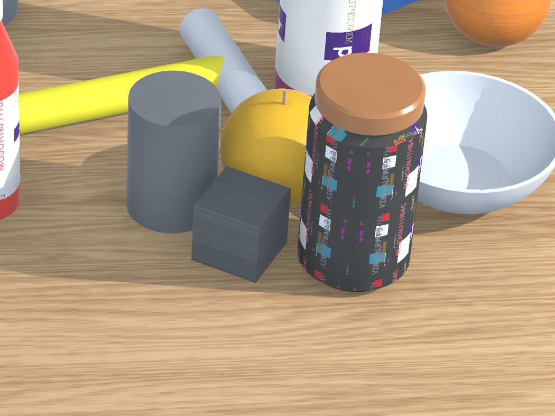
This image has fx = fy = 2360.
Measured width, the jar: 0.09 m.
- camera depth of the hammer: 2.03 m
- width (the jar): 0.09 m
